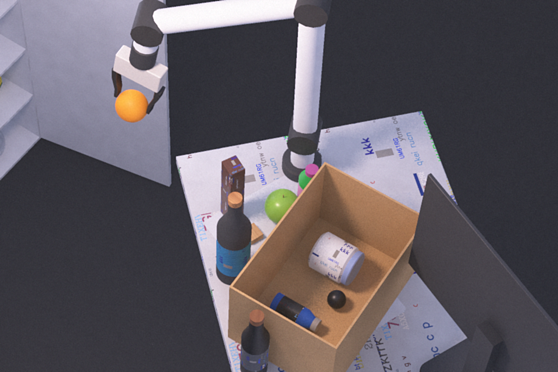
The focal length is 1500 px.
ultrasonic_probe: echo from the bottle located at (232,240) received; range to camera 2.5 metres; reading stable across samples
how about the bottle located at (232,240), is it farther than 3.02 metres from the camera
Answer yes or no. no
